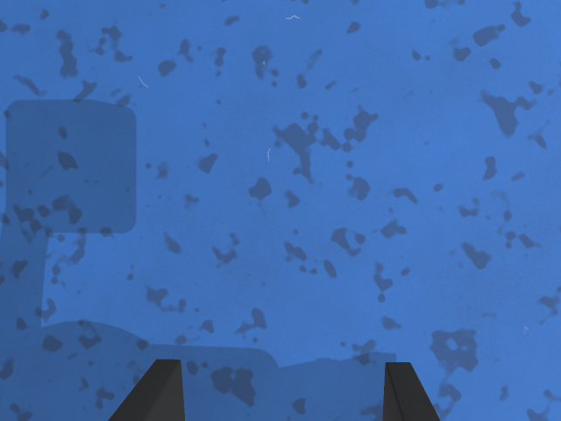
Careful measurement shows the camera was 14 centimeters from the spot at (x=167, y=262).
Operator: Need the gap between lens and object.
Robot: 14 centimeters
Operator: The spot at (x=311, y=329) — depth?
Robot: 13.3 centimeters
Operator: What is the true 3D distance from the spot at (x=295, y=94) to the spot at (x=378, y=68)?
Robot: 2.8 centimeters
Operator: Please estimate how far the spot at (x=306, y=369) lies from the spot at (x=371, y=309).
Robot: 3 centimeters
